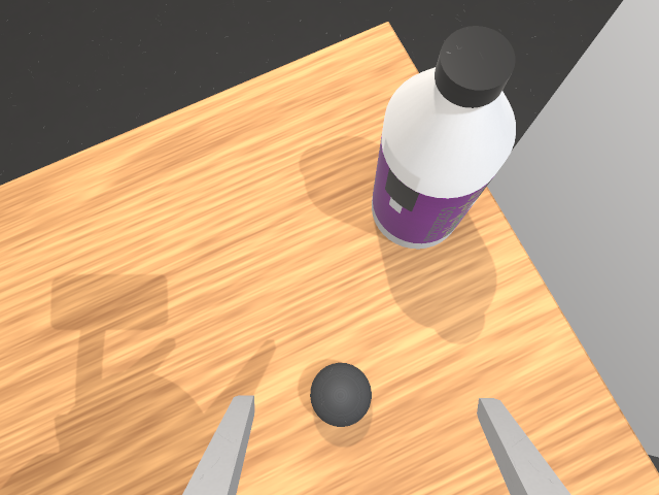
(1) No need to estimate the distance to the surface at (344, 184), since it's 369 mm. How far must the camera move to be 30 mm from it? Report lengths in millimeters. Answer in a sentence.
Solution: Going by the figure you gave, it's 339 mm.
